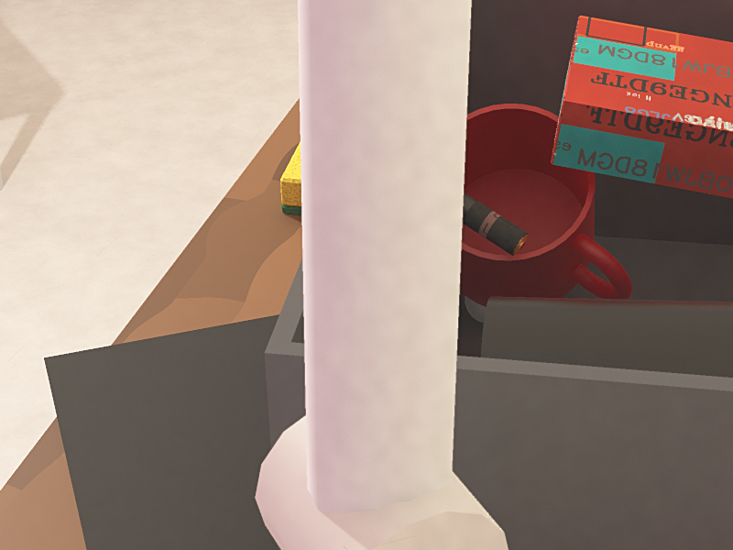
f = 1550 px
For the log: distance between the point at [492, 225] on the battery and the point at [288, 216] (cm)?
25.6 cm

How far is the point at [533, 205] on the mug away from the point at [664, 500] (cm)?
32.9 cm

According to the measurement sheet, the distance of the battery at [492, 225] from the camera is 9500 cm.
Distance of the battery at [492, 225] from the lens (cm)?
Roughly 80.5 cm. The 9500 cm figure must have the wrong number or unit.

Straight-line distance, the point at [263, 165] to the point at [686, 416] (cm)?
56.6 cm

